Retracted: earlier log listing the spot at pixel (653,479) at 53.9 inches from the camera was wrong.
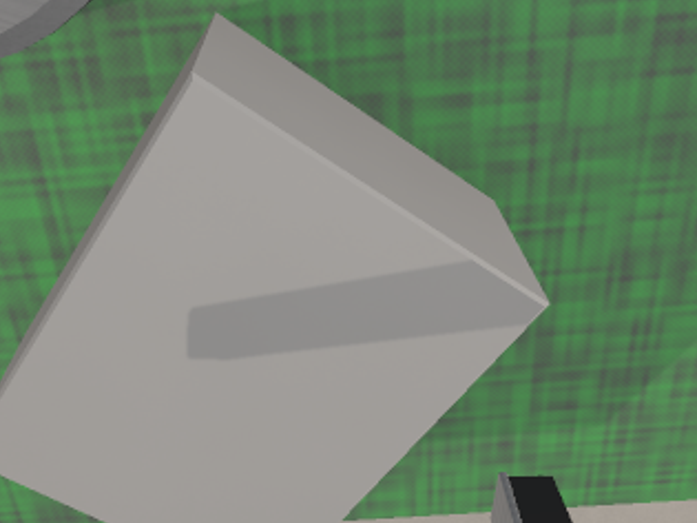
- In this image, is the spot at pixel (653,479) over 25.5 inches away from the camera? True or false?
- False.
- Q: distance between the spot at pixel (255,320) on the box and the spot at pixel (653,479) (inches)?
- My estimate is 5.7 inches.
